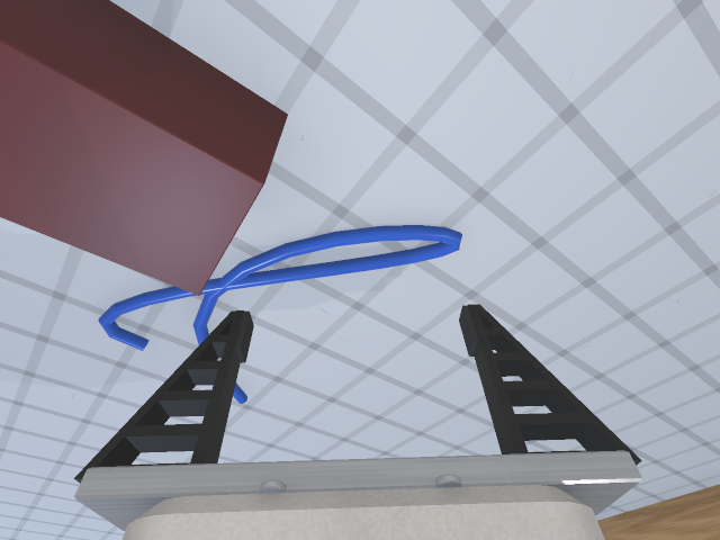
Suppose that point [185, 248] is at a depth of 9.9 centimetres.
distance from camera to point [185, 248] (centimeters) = 9.9
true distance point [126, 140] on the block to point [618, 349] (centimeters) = 23.7
